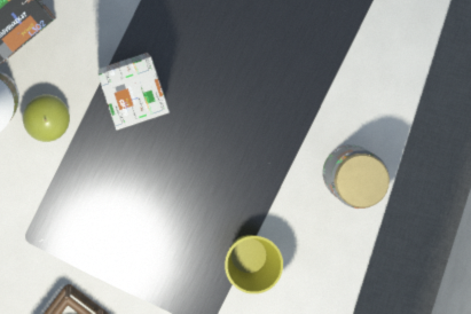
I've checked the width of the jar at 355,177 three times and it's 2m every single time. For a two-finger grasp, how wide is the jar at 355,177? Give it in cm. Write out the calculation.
2m can't be right, so I'll go by the picture.
Distance ≈ 223.7 cm
Opposite edges: (336, 196), (376, 156)
Apparent span = sqrt((376 - 336)^2 + (196 - 156)^2) = 57 px
Focal length ≈ 1760 px
Physical span = distance * apparent span / focal length = 223.7 * 57 / 1760 = 7.2 cm
